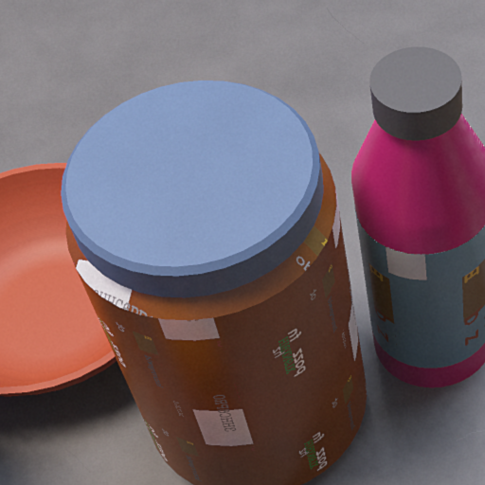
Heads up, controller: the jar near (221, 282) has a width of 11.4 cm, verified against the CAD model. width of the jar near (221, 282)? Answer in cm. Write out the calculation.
True span ≈ 11.4 cm (given)
There's nothing to calculate: the width is 11.4 cm.
